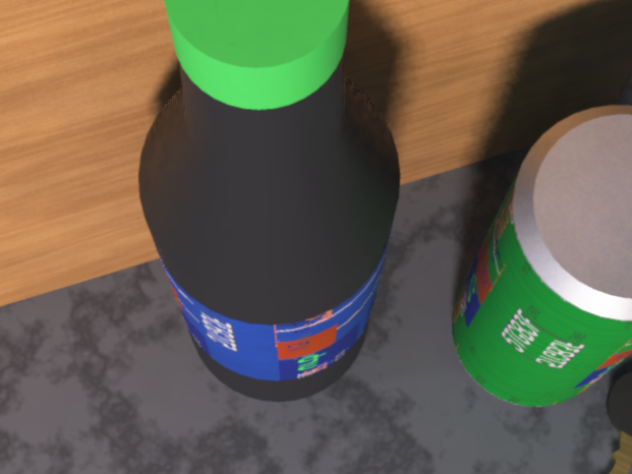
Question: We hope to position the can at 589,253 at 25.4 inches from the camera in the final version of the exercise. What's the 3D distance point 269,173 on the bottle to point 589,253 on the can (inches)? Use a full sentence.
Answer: The direct distance between point 269,173 on the bottle and point 589,253 on the can works out to 3.4 inches.

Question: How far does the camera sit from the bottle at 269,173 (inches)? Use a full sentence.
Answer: Relative to the camera, the bottle at 269,173 sits at a depth of 9.7 inches.

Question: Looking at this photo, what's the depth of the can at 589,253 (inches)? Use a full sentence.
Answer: Seen from the camera, the can at 589,253 lies at a depth of 11.5 inches.

